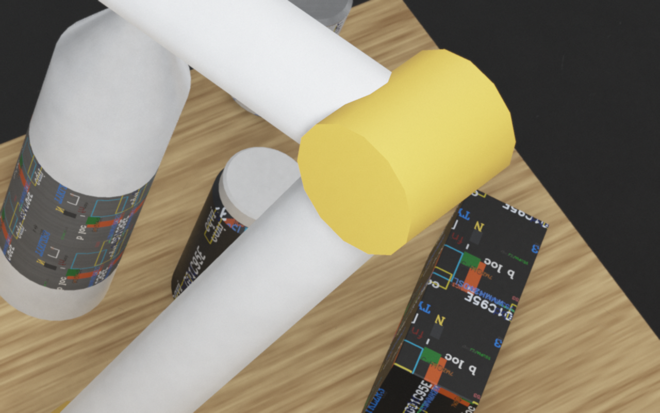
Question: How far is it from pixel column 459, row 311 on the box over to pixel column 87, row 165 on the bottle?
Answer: 11.5 inches.

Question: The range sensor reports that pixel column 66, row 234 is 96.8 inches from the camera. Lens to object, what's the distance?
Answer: 96.8 inches.

